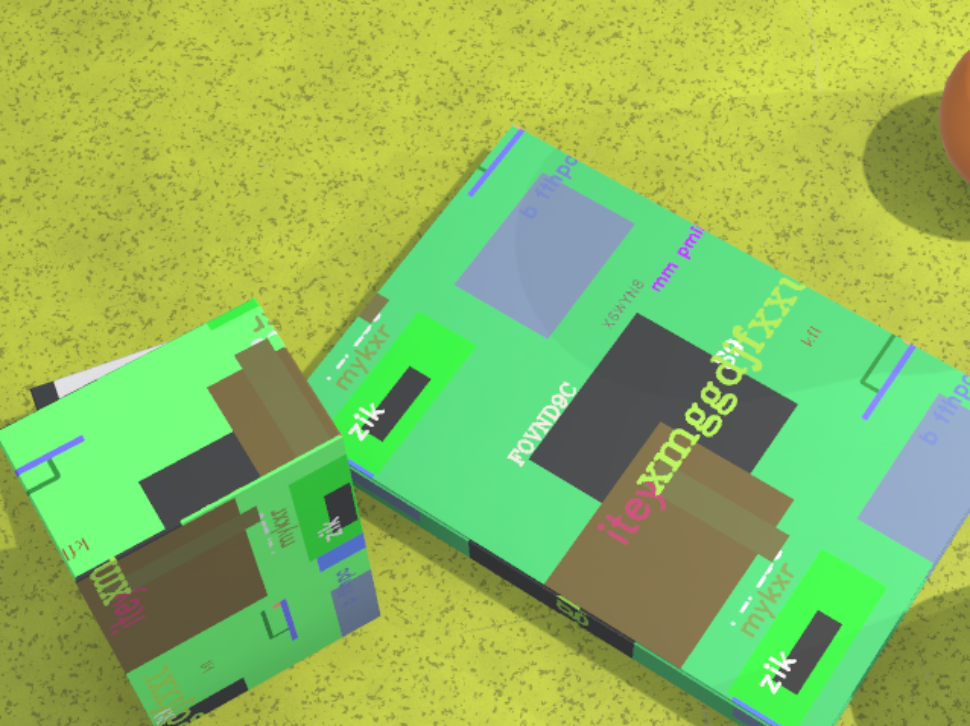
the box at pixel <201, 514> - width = 93 mm
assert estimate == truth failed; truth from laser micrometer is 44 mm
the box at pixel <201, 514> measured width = 44 mm
